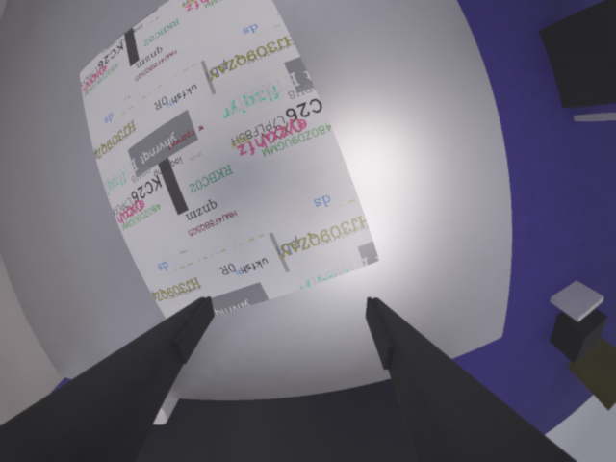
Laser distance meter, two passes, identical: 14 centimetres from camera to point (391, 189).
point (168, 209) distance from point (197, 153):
4 centimetres
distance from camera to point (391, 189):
14 centimetres
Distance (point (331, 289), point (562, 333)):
166 centimetres
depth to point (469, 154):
13 centimetres
